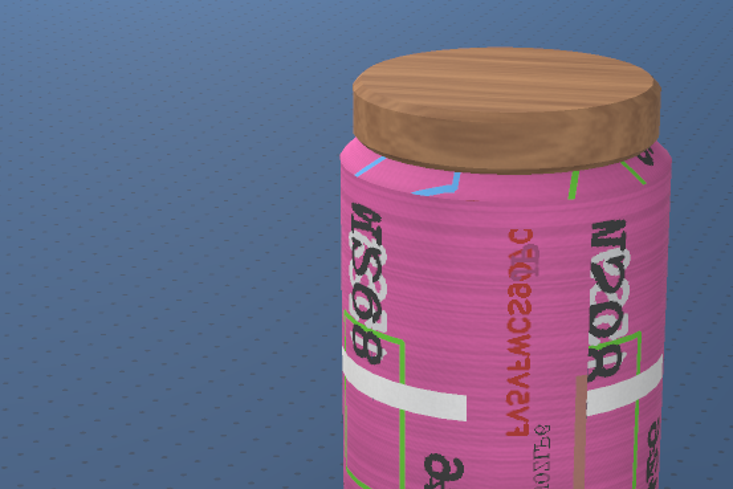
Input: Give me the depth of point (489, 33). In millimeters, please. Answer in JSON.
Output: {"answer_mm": 1187}
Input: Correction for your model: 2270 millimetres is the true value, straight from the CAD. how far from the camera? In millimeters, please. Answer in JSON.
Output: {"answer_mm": 2270}
